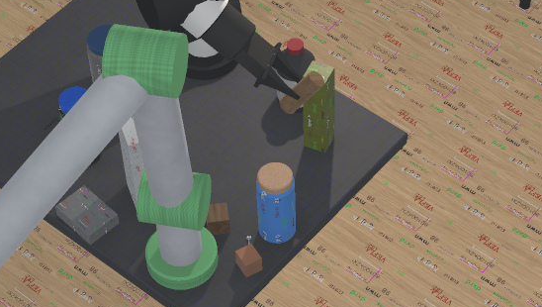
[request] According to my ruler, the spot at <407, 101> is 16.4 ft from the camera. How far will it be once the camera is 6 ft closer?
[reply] 10.4 ft
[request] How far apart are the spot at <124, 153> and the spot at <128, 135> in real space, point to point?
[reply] Approximately 0.4 ft
